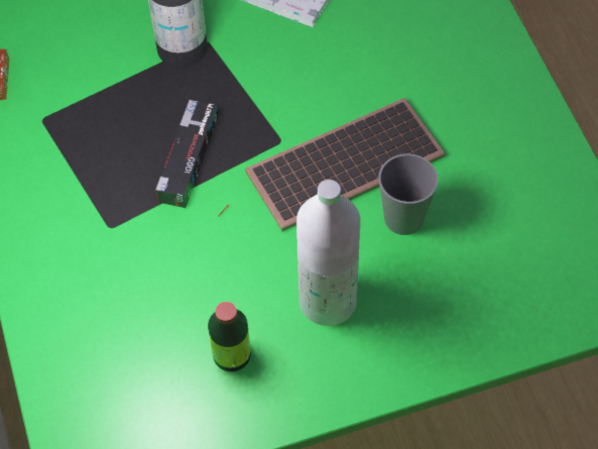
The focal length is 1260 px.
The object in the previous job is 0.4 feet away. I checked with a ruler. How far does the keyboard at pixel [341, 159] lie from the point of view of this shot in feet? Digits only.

6.7

